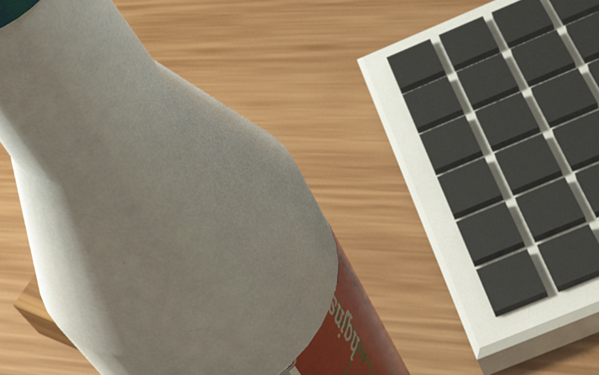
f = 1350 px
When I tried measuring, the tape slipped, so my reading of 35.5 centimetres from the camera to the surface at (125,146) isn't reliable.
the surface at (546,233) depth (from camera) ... 39.6 centimetres.
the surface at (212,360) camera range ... 26.5 centimetres.
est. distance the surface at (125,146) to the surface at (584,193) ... 19.9 centimetres.
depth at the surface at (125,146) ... 23.8 centimetres.
